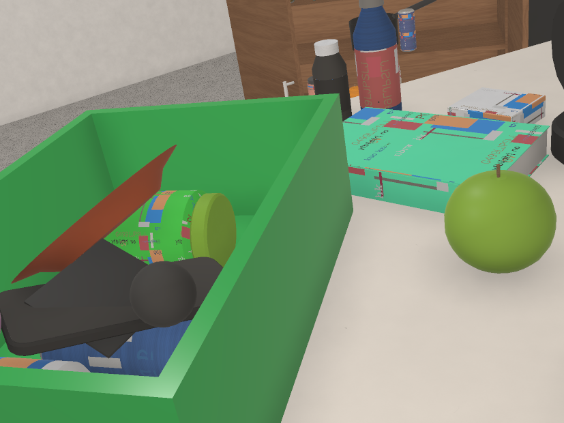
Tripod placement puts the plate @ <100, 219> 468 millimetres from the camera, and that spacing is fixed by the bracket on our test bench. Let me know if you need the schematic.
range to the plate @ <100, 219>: 468 millimetres
